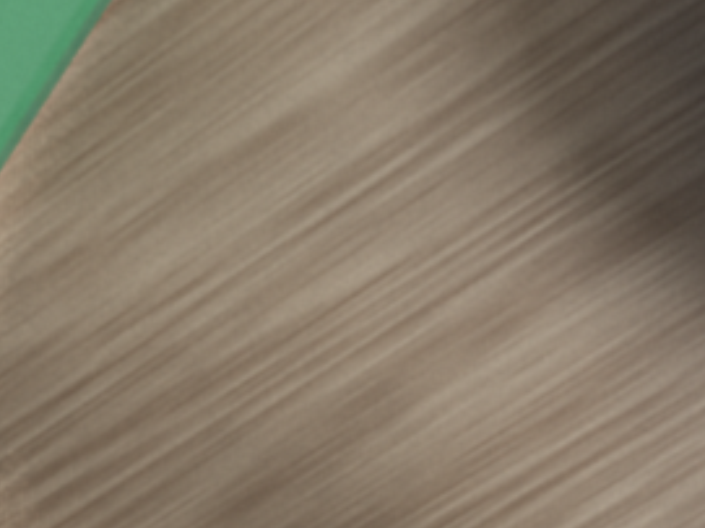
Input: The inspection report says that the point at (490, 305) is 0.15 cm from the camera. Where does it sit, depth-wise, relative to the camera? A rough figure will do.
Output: Roughly 0.15 m. The 0.15 cm figure must have the wrong number or unit.
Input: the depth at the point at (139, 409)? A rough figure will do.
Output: 0.15 m
